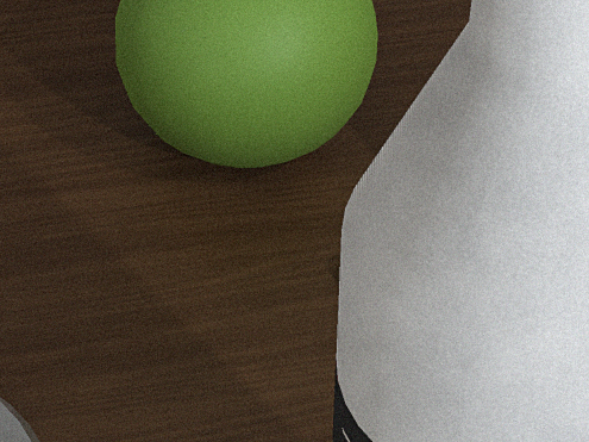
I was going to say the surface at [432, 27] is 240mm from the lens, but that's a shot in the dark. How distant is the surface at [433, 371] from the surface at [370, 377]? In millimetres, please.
21 millimeters

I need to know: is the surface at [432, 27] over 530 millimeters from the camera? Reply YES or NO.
YES

